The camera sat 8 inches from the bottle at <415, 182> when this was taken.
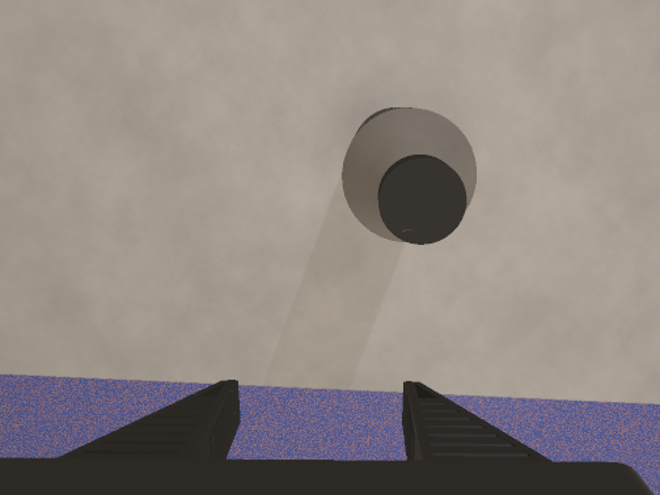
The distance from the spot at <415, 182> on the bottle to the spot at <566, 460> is 67 inches.
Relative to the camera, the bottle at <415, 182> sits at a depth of 8 inches.
